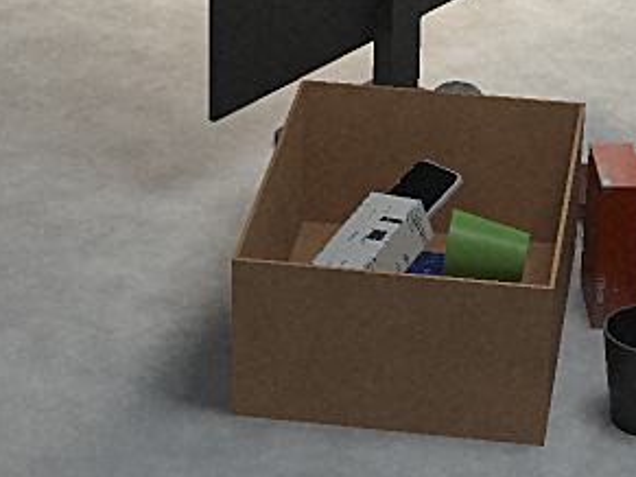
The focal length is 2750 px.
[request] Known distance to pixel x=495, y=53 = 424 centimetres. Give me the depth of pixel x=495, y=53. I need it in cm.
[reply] 424 centimetres.
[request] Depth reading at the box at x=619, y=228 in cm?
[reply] 344 centimetres.
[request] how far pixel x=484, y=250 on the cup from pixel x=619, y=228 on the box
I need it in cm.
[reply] 19 centimetres.
